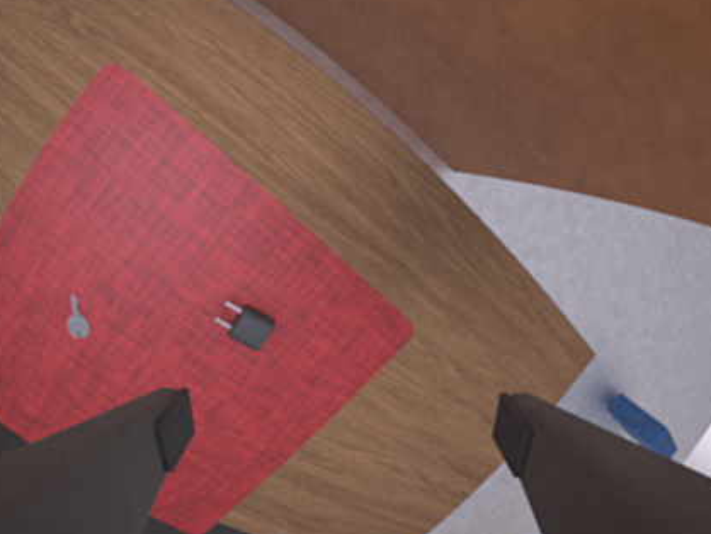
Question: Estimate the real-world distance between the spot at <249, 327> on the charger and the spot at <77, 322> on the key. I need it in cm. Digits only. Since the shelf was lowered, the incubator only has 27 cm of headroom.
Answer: 17.6

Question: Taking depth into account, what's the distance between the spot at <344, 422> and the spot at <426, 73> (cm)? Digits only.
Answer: 73.2

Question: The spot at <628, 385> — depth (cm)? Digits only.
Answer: 198.1

